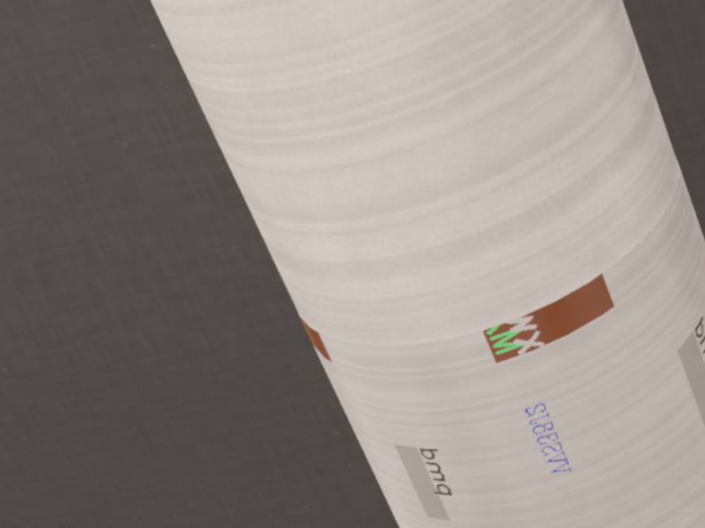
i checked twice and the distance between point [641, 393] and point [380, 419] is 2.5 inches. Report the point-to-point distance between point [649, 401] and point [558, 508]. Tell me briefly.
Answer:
The distance from point [649, 401] to point [558, 508] is 1.3 inches.
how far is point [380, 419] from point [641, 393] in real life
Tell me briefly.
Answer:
Measured in 3D, the distance from point [641, 393] to point [380, 419] is 2.5 inches.
